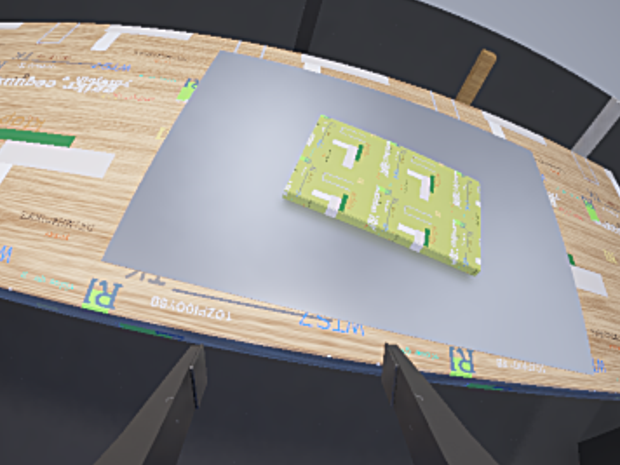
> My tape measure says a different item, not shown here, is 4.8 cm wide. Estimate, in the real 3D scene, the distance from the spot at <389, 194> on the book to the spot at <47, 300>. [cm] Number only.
38
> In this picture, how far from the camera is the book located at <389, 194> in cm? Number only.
48.5
